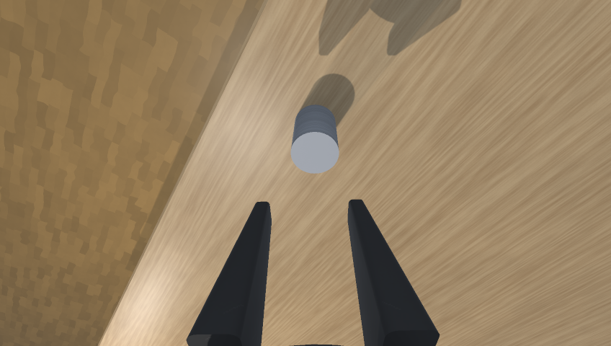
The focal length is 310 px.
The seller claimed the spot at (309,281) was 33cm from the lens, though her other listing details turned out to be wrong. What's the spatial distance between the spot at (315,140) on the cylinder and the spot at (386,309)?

10.9cm

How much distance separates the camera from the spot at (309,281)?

30.2cm

